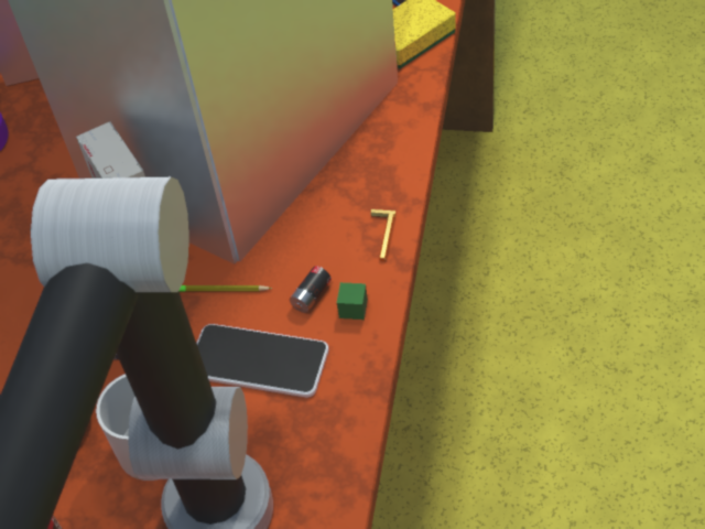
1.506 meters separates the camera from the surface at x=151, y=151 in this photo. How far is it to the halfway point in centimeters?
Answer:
Going by the figure you gave, it's 75.3cm.
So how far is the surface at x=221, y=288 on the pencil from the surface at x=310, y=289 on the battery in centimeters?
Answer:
Straight line: 13.4cm.
